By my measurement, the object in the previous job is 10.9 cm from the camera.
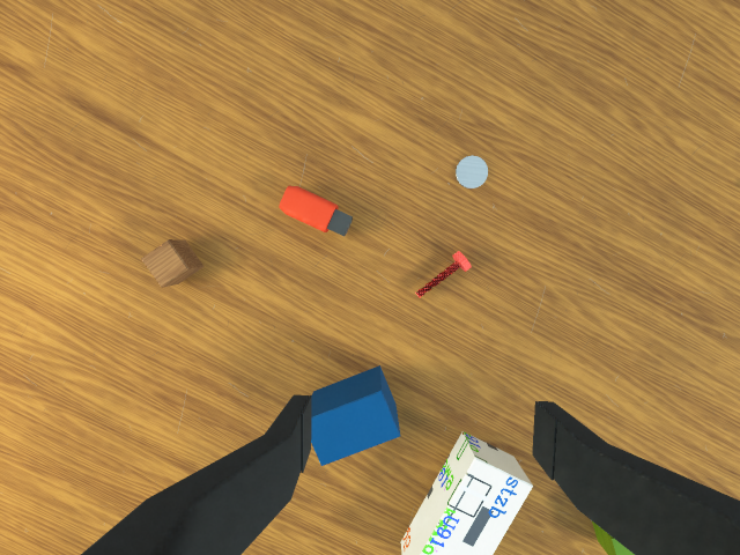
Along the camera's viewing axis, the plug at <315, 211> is 23.8 cm out.
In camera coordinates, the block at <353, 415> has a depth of 22.2 cm.
